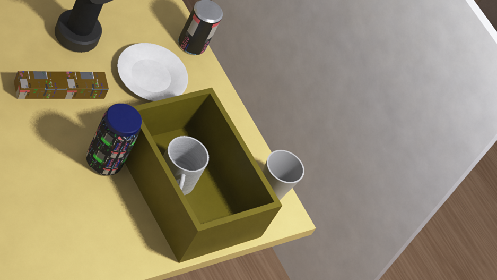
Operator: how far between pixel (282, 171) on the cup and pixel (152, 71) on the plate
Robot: 0.36 meters
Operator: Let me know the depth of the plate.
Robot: 2.88 meters
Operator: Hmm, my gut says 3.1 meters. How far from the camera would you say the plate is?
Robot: 2.88 meters
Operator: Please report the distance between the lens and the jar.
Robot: 2.58 meters
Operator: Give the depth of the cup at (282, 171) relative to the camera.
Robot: 2.77 meters
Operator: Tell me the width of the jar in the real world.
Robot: 0.08 meters
